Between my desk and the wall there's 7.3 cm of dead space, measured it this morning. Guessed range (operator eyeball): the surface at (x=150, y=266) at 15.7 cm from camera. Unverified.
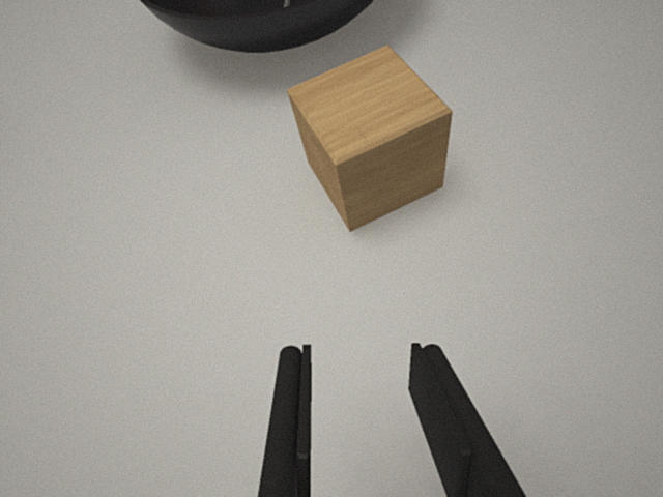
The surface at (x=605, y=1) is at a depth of 24.5 cm.
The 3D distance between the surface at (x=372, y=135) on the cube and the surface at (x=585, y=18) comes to 18.2 cm.
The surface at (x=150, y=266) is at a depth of 20 cm.
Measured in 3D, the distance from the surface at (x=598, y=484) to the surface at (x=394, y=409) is 6.7 cm.
